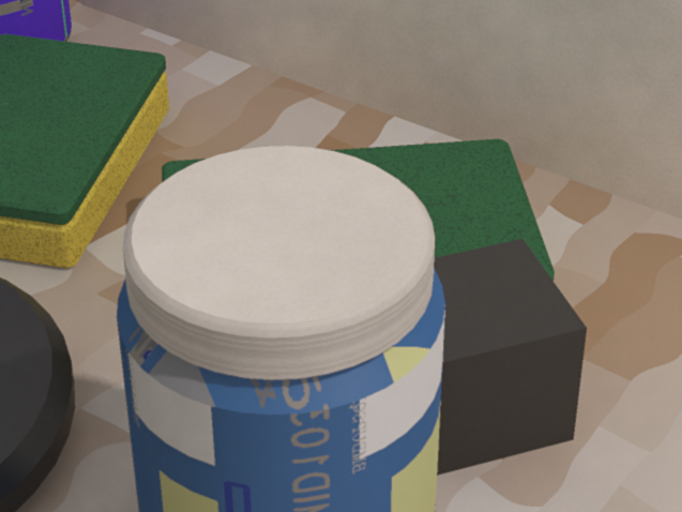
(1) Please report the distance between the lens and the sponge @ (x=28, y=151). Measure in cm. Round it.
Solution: 52 centimetres
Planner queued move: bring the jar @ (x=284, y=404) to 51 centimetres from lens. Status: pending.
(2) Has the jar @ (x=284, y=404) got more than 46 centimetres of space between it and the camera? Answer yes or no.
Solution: no
